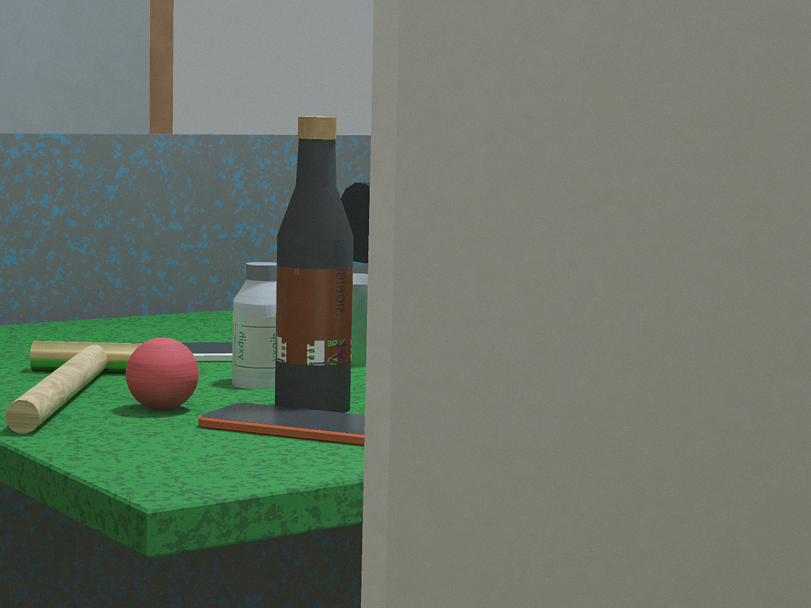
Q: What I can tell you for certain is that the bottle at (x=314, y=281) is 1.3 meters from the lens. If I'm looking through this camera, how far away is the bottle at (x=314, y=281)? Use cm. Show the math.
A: Depth ~ 130.0 cm (given)
So the depth is 130.0 cm.
